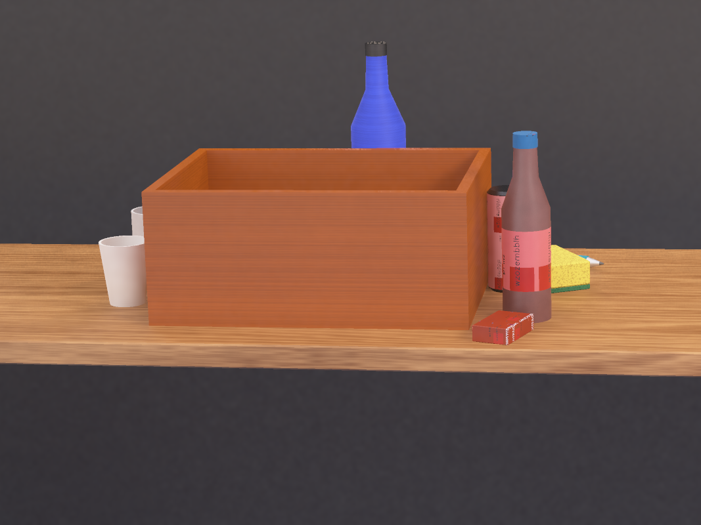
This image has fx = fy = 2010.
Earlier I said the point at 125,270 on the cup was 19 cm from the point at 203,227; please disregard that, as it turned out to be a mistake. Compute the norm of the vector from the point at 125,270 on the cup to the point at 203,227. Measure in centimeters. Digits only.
17
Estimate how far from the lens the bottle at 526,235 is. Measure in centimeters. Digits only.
244
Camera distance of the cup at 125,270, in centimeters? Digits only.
258
